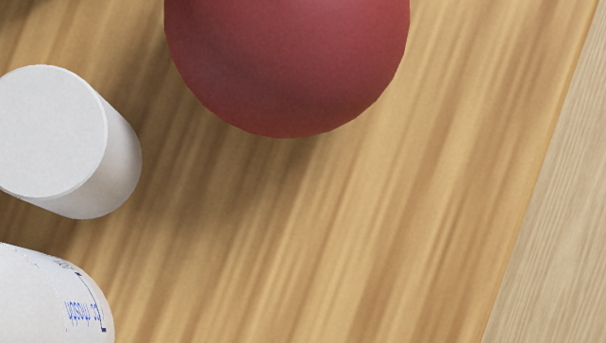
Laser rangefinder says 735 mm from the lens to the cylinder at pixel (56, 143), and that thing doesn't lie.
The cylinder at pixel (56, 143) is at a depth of 735 mm.
